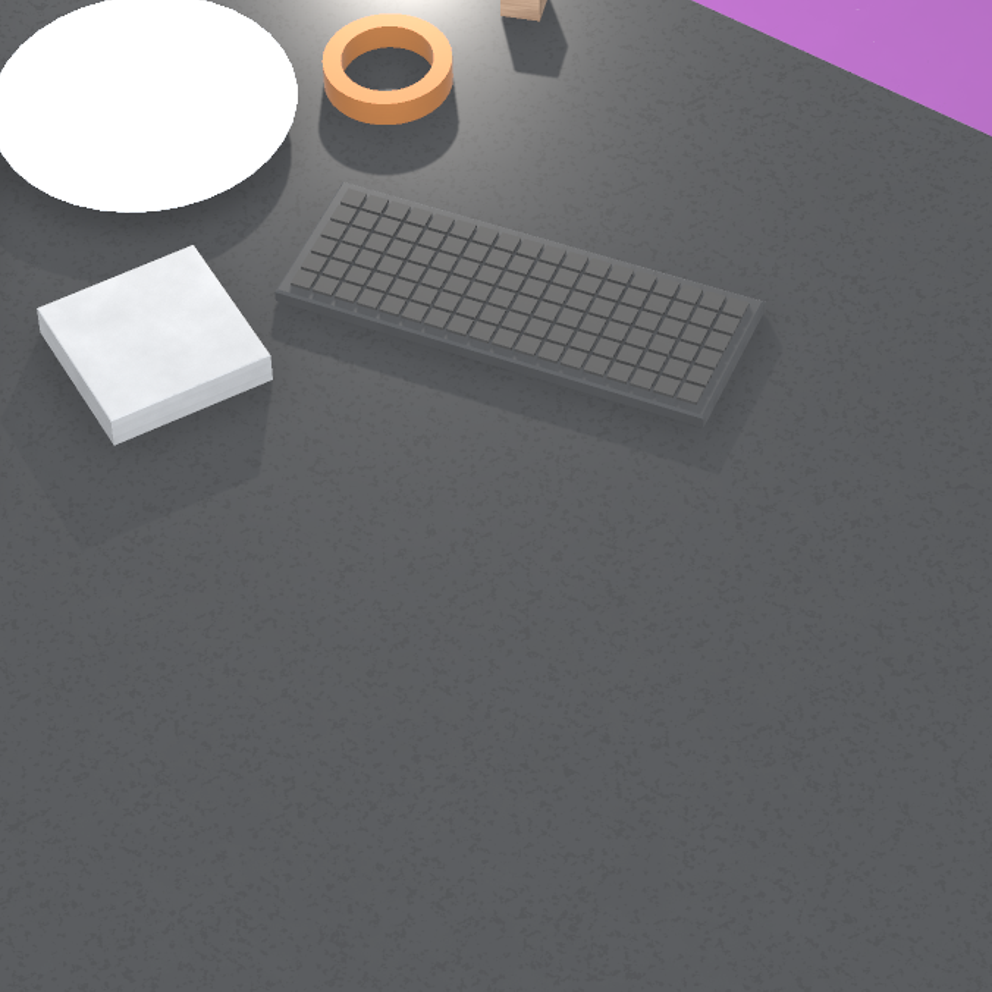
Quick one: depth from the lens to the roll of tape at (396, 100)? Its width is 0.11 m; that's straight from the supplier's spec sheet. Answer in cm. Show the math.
Real size = 11.0 cm (from the question)
Edges: (323, 68), (452, 68)
Size in the image = 452 − 323 = 129 px
Focal length ≈ 4520 px
Distance = focal length × real size ÷ size in the image = 4520 × 11.0 ÷ 129 = 385.4 cm
